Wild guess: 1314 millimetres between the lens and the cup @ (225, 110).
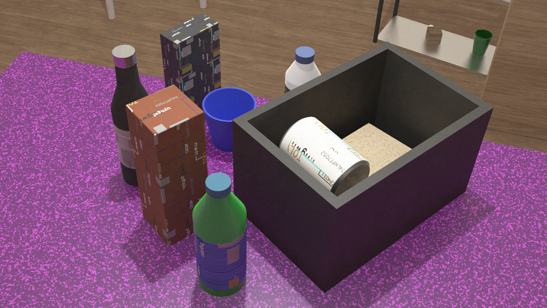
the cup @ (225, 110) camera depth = 1099 millimetres
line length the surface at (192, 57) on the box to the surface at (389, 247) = 417 millimetres
